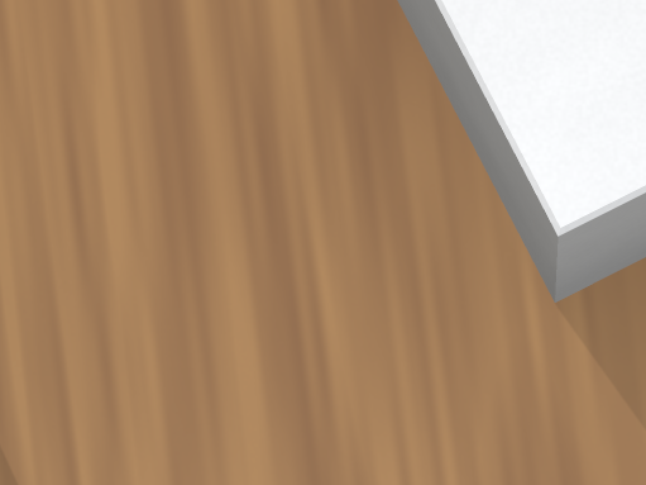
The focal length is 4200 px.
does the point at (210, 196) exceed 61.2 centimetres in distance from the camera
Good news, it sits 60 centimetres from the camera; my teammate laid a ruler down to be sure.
Nope.
